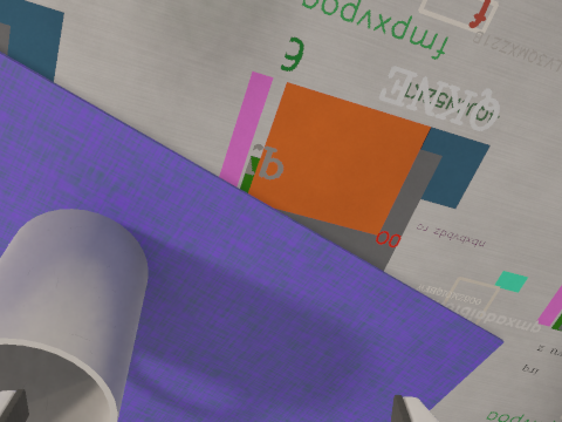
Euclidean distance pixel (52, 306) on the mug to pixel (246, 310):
0.14 m
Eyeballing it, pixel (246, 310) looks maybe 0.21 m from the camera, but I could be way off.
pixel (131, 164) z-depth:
0.291 m
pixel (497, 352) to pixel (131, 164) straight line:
0.276 m
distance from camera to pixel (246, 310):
0.344 m
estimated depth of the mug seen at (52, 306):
0.228 m
